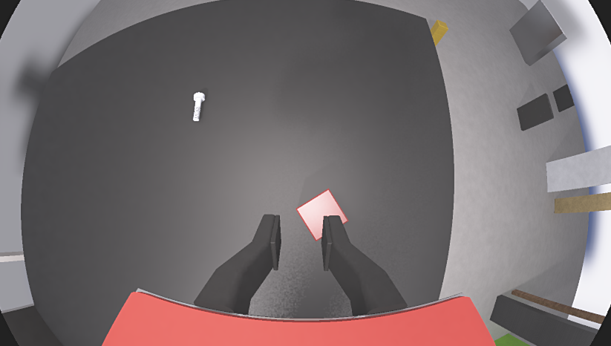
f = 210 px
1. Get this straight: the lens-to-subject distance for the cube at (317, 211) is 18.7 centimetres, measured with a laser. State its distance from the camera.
18.7 centimetres
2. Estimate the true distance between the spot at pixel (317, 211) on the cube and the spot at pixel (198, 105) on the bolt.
Around 19.8 centimetres
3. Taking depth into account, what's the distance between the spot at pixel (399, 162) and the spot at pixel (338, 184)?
Around 7.9 centimetres
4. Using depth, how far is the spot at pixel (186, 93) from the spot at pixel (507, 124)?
Around 193.7 centimetres
